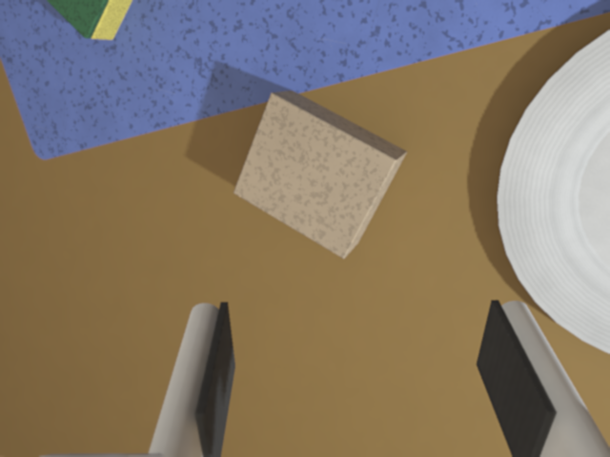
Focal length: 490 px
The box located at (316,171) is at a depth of 36 centimeters.
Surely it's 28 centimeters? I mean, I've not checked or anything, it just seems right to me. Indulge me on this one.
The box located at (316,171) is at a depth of 36 centimeters.
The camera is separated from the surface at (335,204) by 36 centimeters.
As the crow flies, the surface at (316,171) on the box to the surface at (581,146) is 17 centimeters.
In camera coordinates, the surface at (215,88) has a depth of 41 centimeters.
